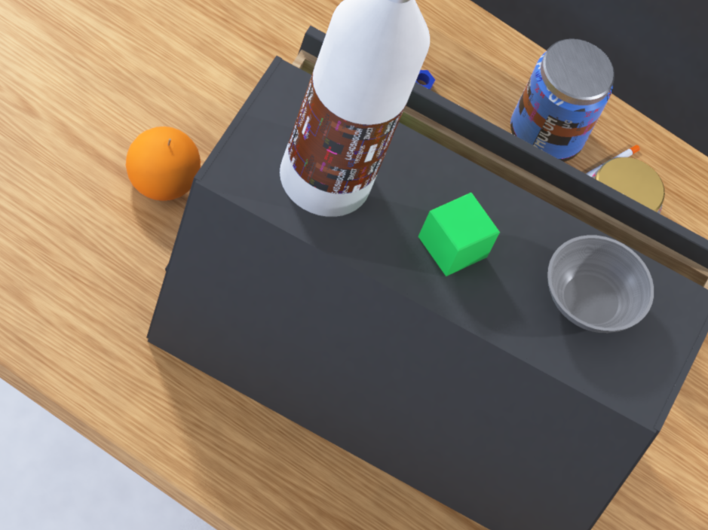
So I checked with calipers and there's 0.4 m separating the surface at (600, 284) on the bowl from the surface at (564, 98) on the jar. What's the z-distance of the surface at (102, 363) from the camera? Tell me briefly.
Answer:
2.5 m from the camera.
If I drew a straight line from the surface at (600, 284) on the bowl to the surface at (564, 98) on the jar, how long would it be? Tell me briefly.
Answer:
0.4 m
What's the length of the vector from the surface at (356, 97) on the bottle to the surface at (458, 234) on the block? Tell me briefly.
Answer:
0.19 m
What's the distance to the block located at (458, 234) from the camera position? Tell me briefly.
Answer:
Depth: 2.24 m.
